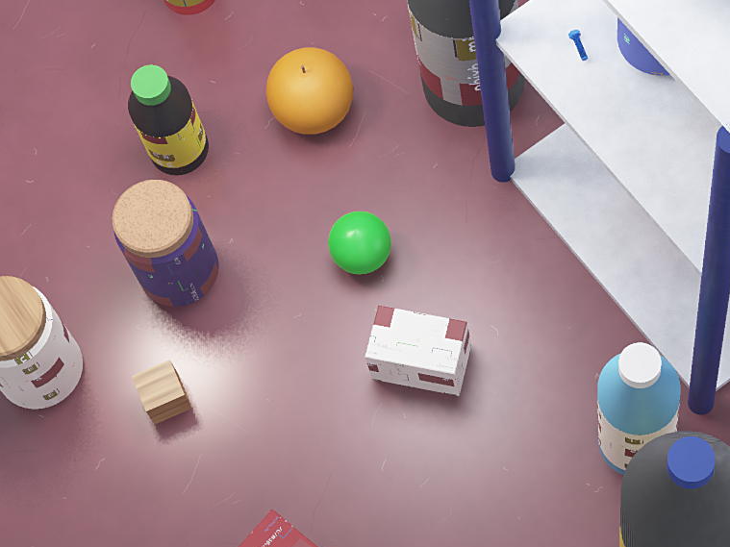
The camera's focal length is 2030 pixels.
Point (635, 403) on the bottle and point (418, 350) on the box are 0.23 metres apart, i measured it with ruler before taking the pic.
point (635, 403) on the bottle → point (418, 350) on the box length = 0.23 metres
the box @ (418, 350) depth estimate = 1.77 metres
